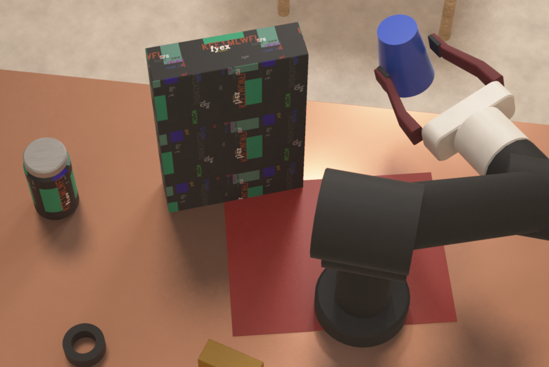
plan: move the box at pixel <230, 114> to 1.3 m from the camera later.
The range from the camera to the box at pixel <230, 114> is 1.56 m.
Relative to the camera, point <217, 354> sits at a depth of 1.57 m.
